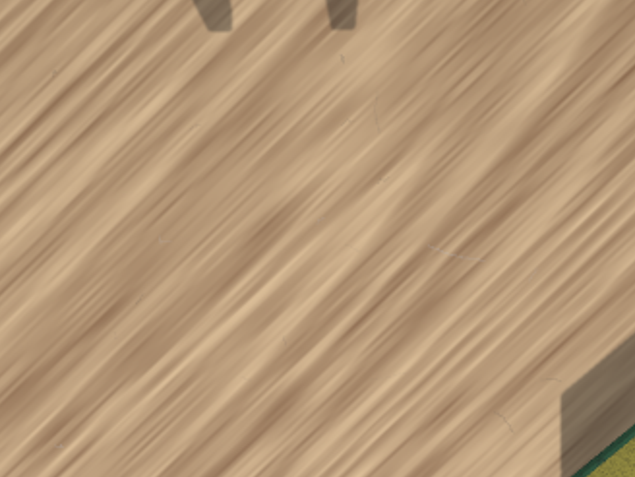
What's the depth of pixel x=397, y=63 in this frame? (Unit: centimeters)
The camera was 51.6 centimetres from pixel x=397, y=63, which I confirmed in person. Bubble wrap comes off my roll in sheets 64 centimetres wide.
51.6

